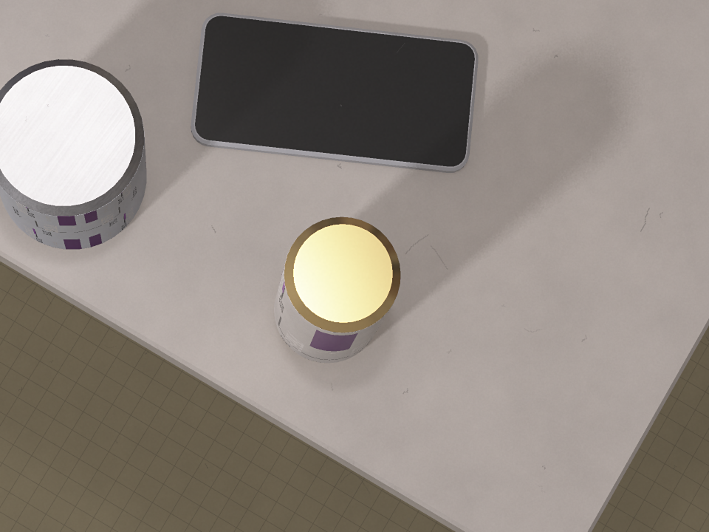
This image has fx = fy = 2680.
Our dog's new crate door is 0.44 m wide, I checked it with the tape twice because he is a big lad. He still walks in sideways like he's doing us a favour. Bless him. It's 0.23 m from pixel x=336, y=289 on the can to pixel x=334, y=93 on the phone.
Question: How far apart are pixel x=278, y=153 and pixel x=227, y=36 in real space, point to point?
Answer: 0.09 m.

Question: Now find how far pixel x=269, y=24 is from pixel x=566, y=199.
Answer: 0.23 m.

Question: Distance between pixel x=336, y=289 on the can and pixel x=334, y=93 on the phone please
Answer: 0.23 m.

